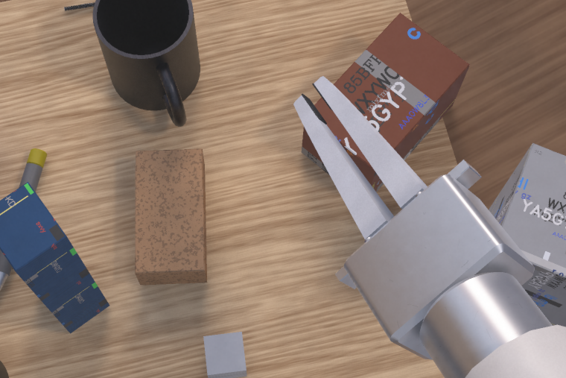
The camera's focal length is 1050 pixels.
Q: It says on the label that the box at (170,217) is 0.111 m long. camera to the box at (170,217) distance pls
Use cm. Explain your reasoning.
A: Physical span: about 11.1 cm (given)
Edges: (168, 150), (171, 283)
Apparent span = sqrt((171 - 168)^2 + (283 - 150)^2) = 133 px
Depth = focal length * physical span / apparent span = 1050 * 11.1 / 133 = 87.6 cm
